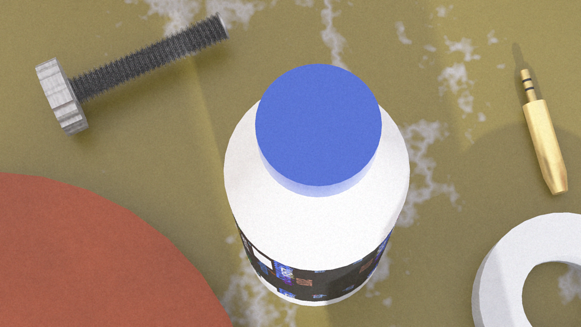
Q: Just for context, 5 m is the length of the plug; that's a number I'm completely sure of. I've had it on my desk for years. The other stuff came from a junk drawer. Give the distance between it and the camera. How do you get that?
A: 5 m can't be right, so I'll go by the picture.
Actual size ≈ 5.0 cm
Endpoints: (523, 69), (560, 193)
Size in the image = √((560 - 523)² + (193 - 69)²) = 129 px
Focal length ≈ 1120 px
Distance = focal length × actual size / size in the image = 1120 × 5.0 / 129 = 43.4 cm
